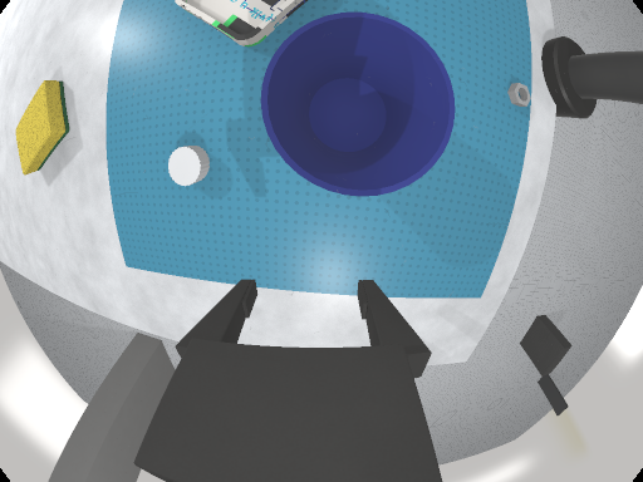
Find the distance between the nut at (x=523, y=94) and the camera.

Looks like 137 millimeters.

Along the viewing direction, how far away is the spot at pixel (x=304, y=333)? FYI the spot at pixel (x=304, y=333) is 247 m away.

Roughly 247 millimeters. The 247 m figure must have the wrong number or unit.

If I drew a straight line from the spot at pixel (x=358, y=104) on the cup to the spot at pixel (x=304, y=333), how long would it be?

Just about 221 millimeters.

